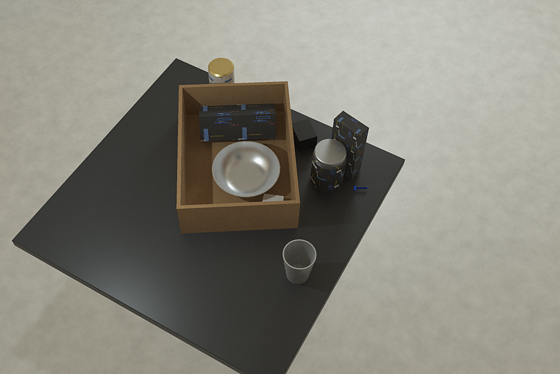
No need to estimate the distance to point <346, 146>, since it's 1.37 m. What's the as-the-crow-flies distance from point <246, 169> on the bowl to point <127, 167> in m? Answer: The vector from point <246, 169> on the bowl to point <127, 167> has a length of 0.25 meters.
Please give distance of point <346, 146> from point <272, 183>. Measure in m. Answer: A straight line from point <346, 146> to point <272, 183> would be 0.17 meters long.
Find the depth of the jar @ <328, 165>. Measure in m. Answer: The distance between the lens and the jar @ <328, 165> is 1.33 meters.
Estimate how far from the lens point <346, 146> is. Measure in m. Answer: Point <346, 146> is at a depth of 1.37 meters.
